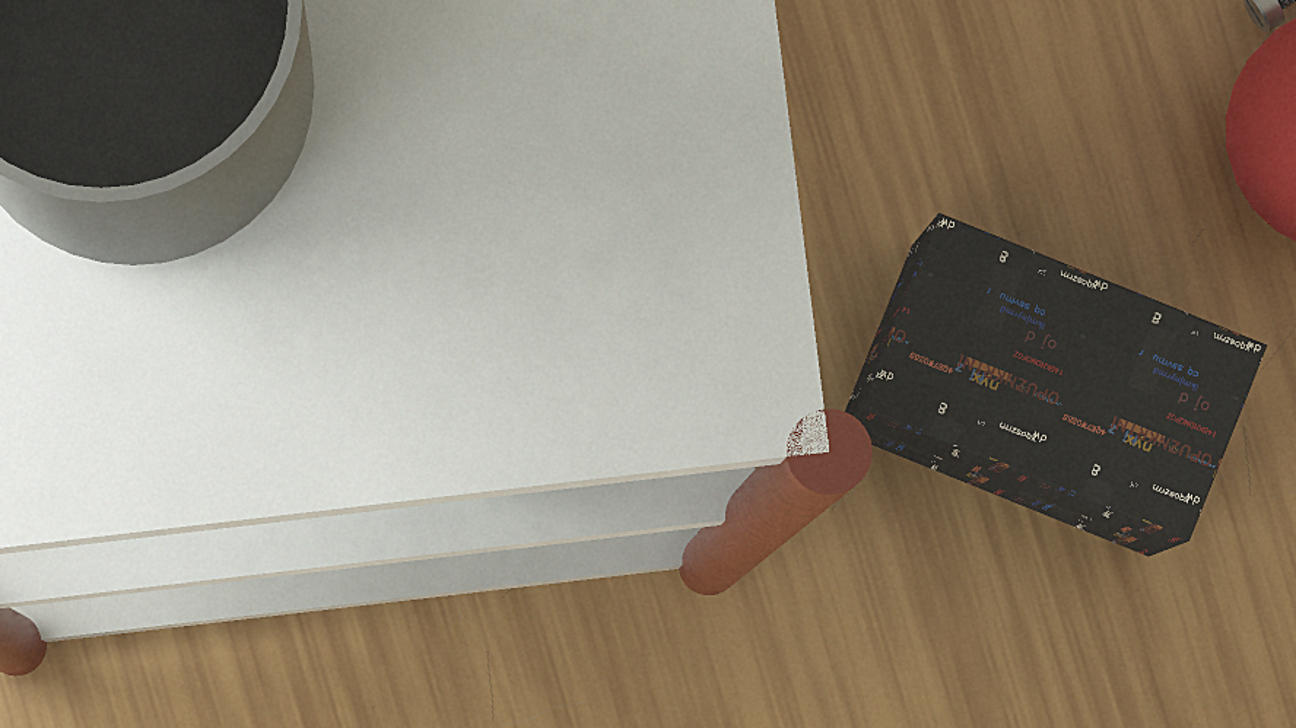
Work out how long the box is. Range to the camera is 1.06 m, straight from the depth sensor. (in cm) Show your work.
Distance from the camera ≈ 106.0 cm (as stated)
Edges: (881, 319), (1222, 456)
Apparent span = √((1222 − 881)² + (456 − 319)²) = 367 px
Focal length ≈ 3880 px
True span = distance from the camera × apparent span ÷ focal length = 106.0 × 367 ÷ 3880 = 10.0 cm
